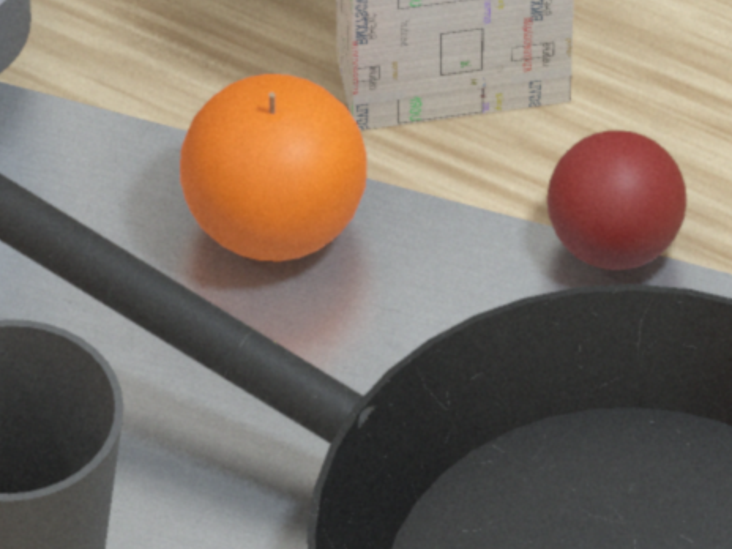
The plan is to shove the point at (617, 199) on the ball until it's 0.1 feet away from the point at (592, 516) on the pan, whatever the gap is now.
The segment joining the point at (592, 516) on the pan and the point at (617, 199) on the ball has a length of 0.4 feet.
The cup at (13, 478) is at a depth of 9.2 feet.
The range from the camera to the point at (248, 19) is 9.8 feet.
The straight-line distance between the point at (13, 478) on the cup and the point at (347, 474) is 0.4 feet.
